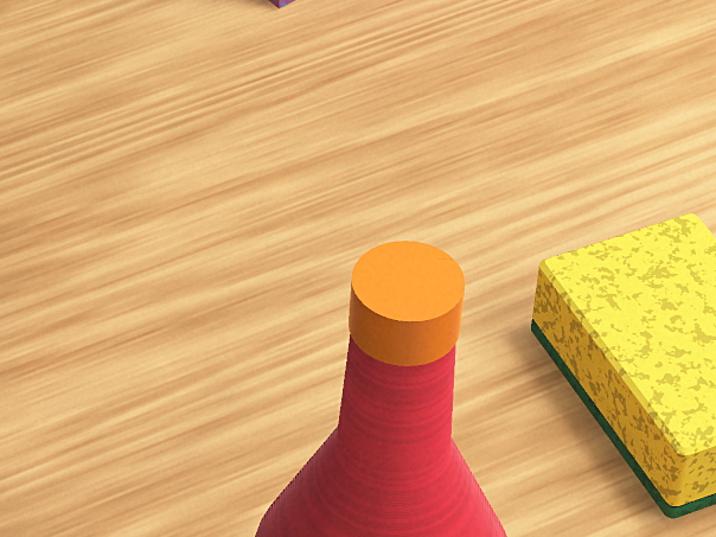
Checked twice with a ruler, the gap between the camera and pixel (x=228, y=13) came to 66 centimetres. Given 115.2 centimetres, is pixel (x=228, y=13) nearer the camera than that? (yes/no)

yes

